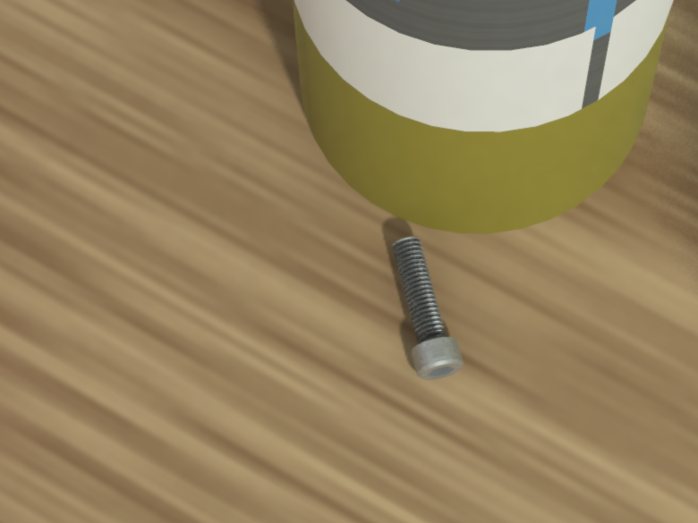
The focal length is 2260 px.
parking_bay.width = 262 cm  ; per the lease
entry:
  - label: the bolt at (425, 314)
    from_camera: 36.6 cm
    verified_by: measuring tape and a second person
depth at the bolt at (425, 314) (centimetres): 36.6
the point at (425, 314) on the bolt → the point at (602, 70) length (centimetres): 5.5
